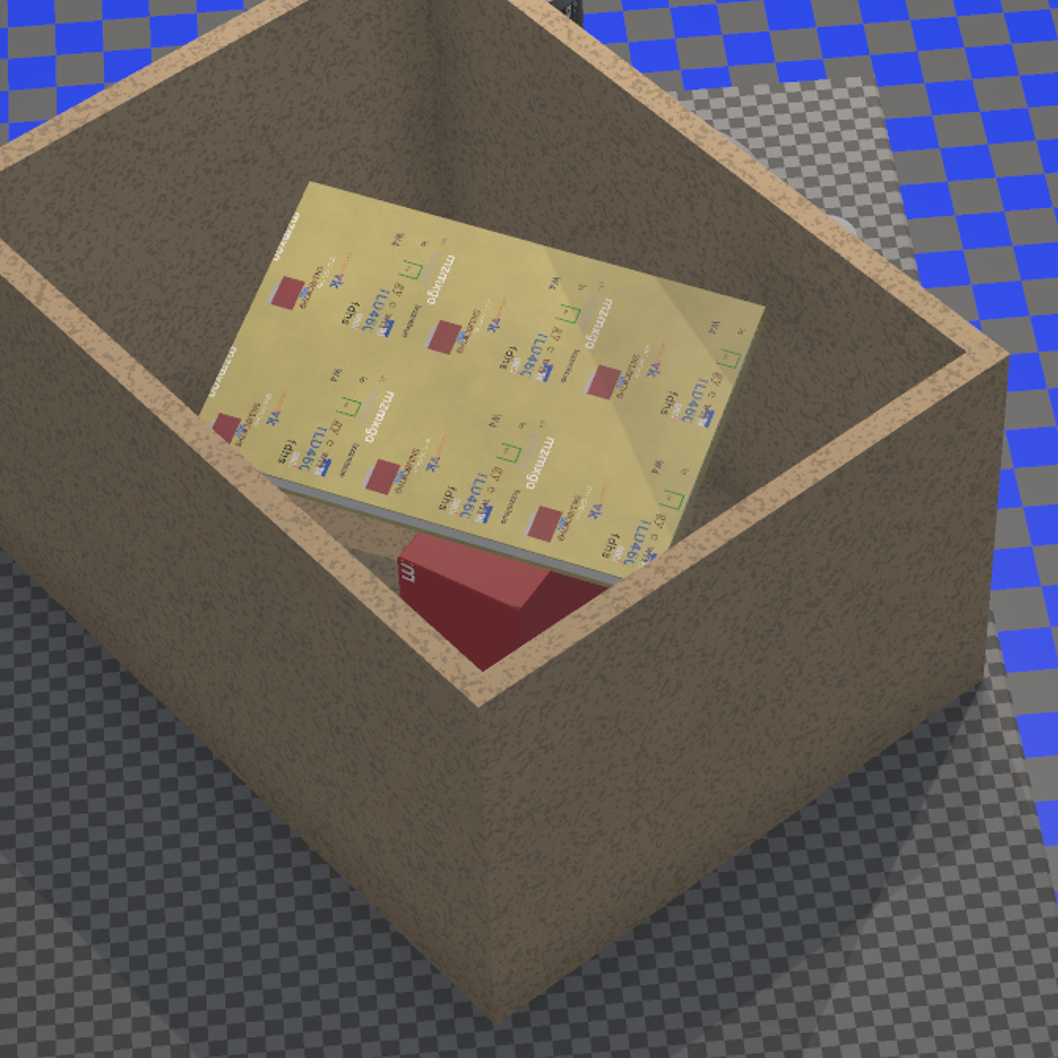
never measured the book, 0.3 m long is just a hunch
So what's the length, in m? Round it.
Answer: 0.2 m.
